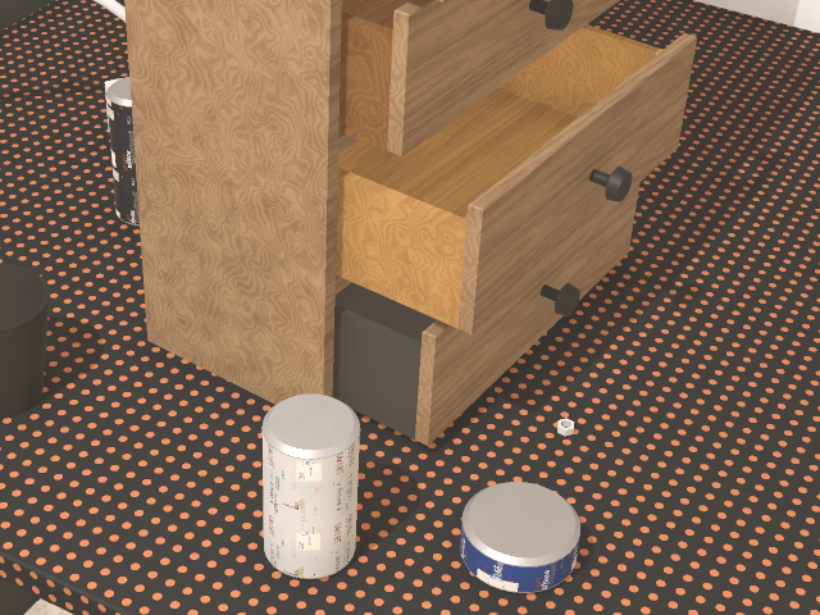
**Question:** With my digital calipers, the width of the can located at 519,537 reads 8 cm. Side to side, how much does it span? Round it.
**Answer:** The width across the can located at 519,537 works out to 8 cm.

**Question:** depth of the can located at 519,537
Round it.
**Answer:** Measured from the camera, the can located at 519,537 is 105 cm away.

